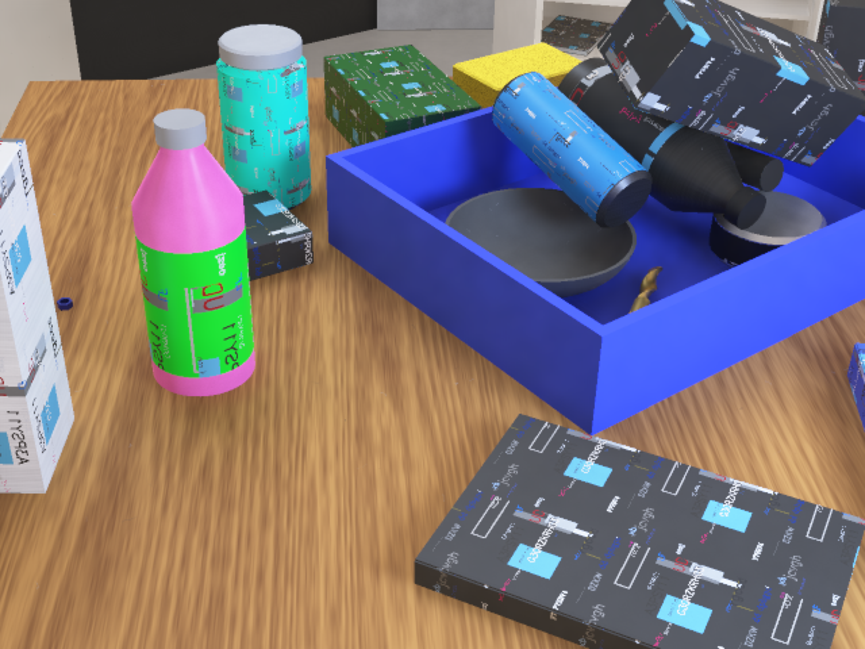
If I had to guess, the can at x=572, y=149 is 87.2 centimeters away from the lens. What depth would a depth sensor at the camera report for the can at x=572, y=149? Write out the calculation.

True size ≈ 5.2 cm
Endpoints: (546, 173), (595, 123)
Size in pixels = sqrt((595 - 546)^2 + (173 - 123)^2) = 70 px
Focal length ≈ 1240 px
Depth = focal length * true size / size in pixels = 1240 * 5.2 / 70 = 92.1 cm
